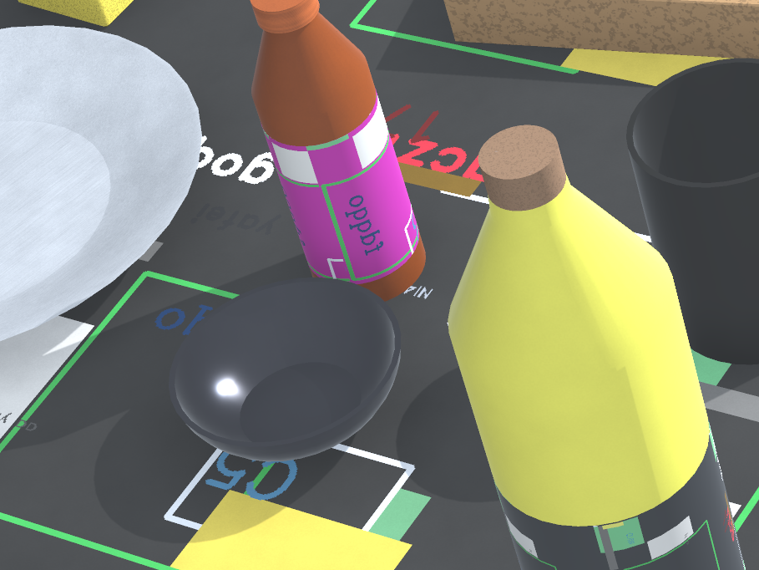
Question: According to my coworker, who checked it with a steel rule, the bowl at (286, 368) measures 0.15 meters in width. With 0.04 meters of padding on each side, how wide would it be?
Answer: That would be 0.23 meters.

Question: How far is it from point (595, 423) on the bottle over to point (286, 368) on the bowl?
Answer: 0.53 meters

